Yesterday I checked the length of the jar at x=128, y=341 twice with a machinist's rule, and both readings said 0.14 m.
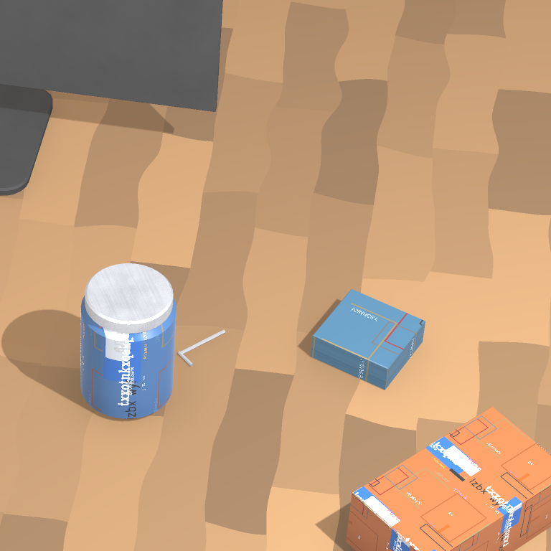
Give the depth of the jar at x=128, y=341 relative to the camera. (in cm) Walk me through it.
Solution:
True size ≈ 14.0 cm (as stated)
Opposite edges: (124, 418), (130, 263)
Size in the image = √((130 − 124)² + (418 − 263)²) = 155 px
Focal length ≈ 2350 px
Depth = focal length × true size ÷ size in the image = 2350 × 14.0 ÷ 155 = 212.3 cm
